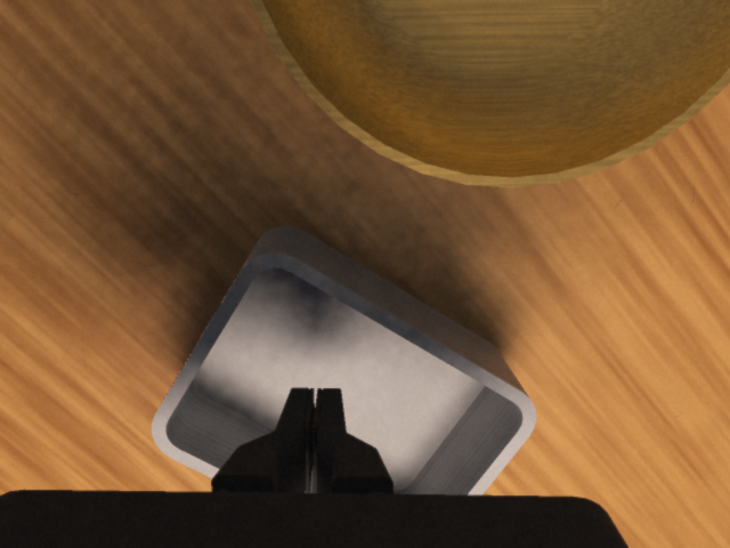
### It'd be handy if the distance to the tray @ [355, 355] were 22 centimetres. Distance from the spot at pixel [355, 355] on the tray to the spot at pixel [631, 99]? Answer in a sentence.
The distance is about 12.8 centimetres.

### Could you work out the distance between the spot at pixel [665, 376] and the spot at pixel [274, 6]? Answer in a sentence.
I'd say 20 centimetres.

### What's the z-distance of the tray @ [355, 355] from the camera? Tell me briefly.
21.8 centimetres, roughly.

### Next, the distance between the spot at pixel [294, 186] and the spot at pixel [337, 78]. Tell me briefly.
About 4.6 centimetres.

